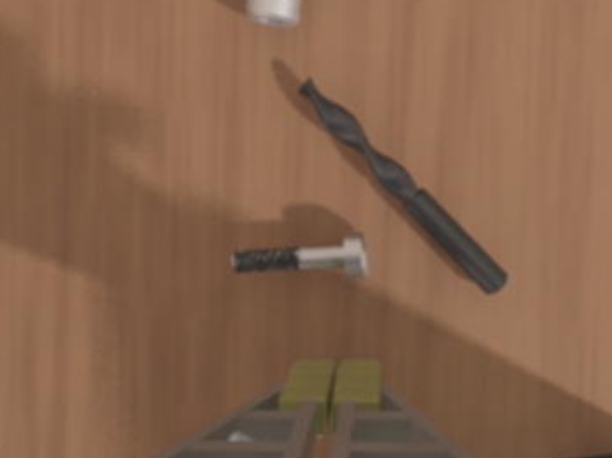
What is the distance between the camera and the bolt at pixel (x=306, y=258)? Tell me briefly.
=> I'd estimate 12.9 centimeters.
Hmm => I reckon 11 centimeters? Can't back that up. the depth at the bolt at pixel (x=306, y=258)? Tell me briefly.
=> 12.9 centimeters or so.
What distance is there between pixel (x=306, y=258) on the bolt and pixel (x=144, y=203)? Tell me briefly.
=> 4.5 centimeters or so.
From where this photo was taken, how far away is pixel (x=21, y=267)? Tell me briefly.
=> Its depth is about 15 centimeters.
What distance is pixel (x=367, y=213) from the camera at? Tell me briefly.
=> Its depth is about 13.3 centimeters.
